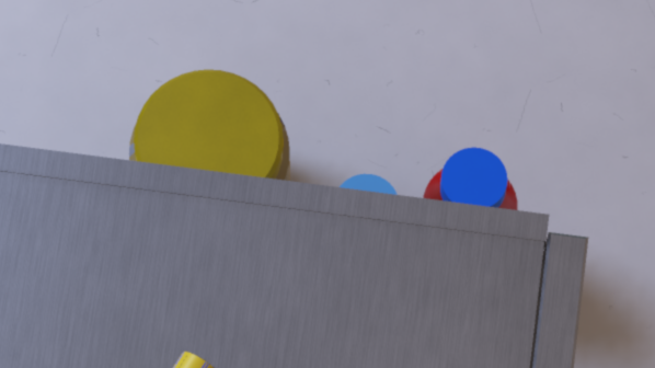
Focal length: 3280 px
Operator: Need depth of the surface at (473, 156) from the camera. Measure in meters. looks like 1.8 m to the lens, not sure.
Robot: about 1.49 m
